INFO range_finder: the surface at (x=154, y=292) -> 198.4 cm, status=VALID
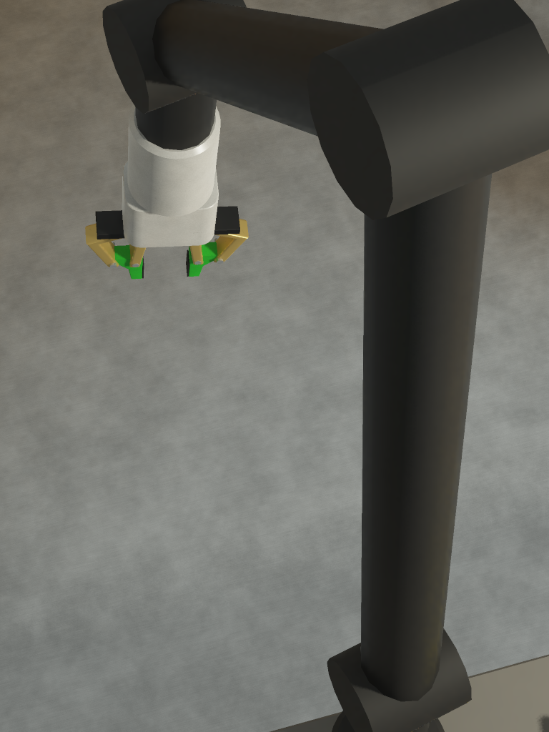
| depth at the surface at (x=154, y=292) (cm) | 198.4 |
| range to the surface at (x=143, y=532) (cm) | 178.1 |
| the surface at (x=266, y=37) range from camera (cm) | 55.1 |
